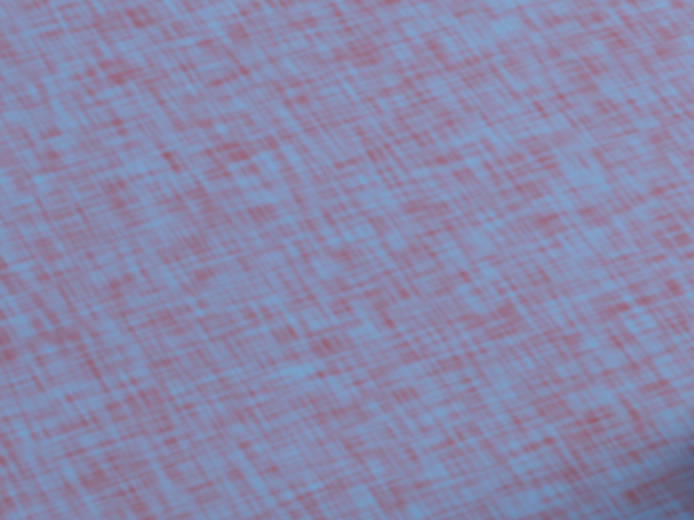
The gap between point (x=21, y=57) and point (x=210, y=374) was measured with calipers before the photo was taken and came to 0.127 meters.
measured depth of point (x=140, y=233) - 0.817 meters
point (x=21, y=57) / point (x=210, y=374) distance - 0.127 meters
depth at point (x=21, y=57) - 0.864 meters
